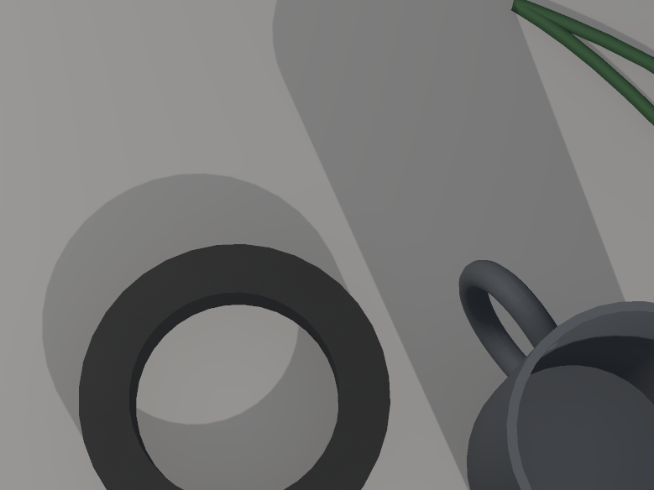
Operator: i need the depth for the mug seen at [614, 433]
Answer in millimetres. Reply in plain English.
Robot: Measured from the camera, the mug seen at [614, 433] is 561 millimetres away.
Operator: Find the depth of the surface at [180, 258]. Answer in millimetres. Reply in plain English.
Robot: The camera is separated from the surface at [180, 258] by 553 millimetres.
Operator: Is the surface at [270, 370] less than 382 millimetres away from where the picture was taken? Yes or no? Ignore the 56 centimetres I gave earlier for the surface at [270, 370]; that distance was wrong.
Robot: no
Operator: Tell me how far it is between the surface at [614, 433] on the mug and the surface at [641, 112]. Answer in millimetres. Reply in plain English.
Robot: The direct distance between the surface at [614, 433] on the mug and the surface at [641, 112] works out to 126 millimetres.
